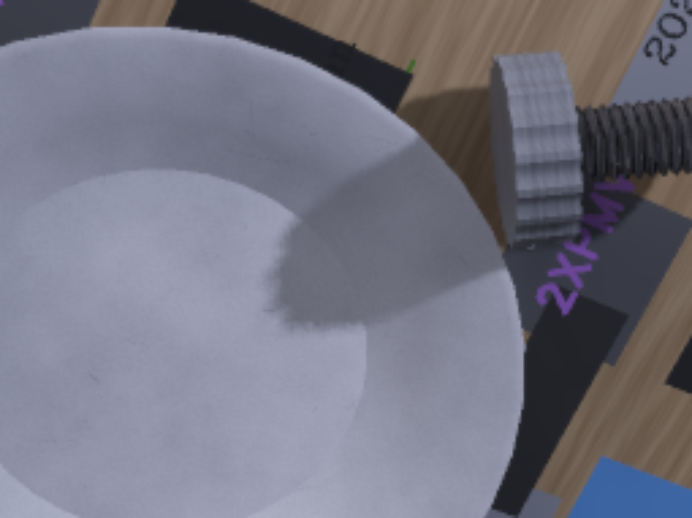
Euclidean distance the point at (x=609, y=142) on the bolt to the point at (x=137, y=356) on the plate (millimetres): 139
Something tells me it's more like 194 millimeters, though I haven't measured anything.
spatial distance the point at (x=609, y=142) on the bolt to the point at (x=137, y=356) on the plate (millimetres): 139
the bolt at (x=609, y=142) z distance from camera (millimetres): 300
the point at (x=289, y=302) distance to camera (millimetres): 341
